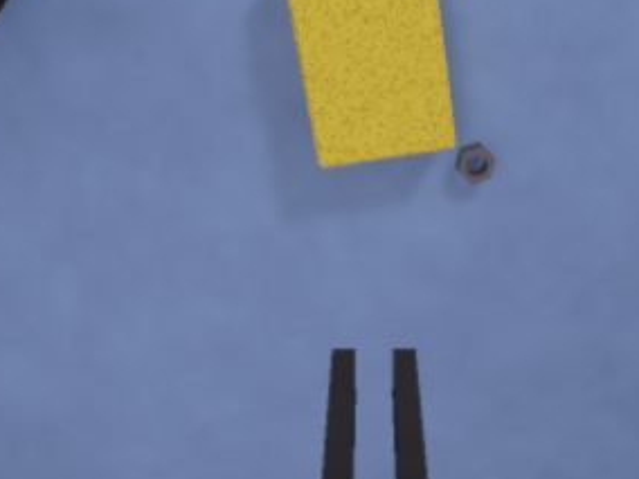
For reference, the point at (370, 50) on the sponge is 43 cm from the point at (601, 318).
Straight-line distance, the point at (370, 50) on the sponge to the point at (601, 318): 43 cm.
